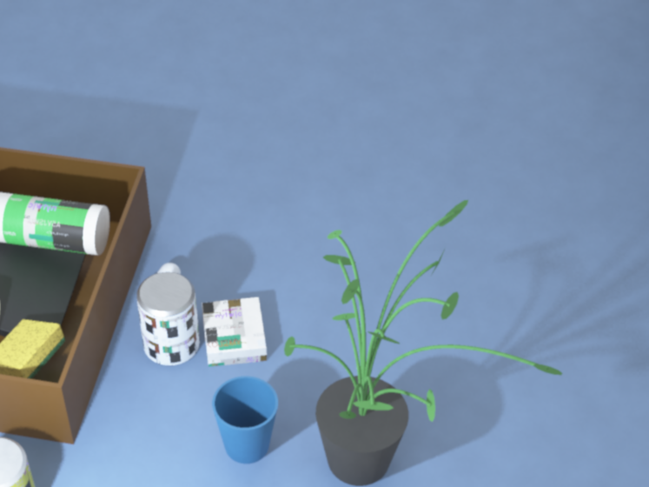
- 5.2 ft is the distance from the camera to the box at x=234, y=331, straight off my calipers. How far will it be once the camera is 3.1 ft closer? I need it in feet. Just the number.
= 2.1
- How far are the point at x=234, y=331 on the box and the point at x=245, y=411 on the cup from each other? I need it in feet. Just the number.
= 0.4
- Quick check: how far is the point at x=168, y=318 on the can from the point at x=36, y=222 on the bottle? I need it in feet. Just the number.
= 0.7
